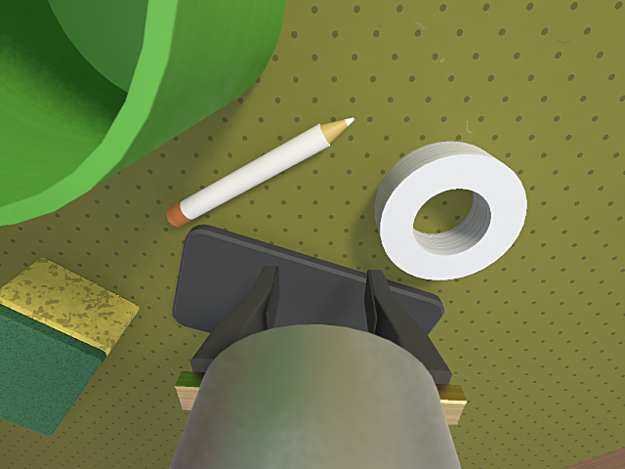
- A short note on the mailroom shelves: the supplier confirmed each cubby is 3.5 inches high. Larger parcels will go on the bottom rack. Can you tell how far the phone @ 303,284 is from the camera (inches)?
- Roughly 7 inches
